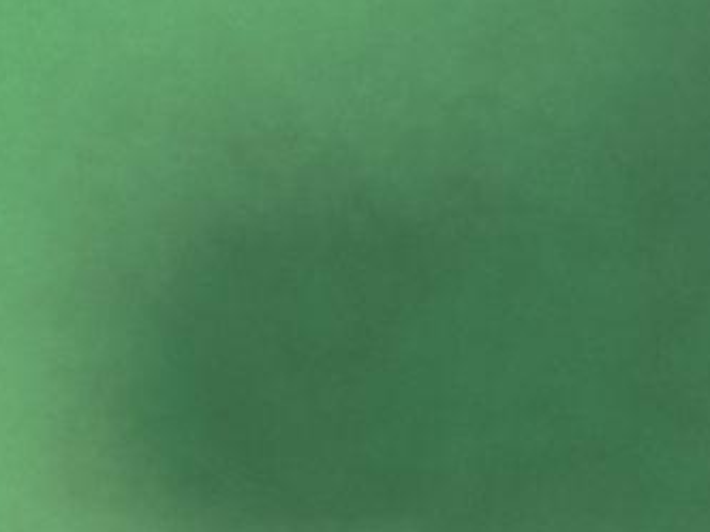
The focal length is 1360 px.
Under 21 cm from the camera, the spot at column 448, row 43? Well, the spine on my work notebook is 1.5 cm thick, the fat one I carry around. yep
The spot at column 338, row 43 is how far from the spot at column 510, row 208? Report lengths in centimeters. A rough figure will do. 3 cm
